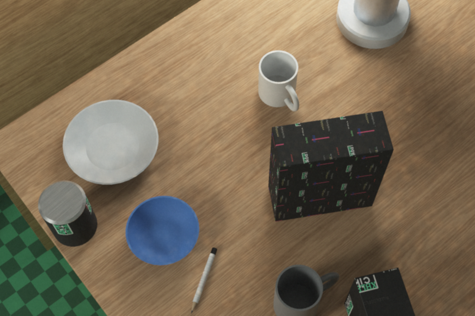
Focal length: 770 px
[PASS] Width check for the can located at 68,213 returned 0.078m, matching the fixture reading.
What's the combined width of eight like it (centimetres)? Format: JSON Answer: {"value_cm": 62.4}
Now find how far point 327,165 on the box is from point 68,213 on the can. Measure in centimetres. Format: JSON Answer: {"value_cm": 44.4}
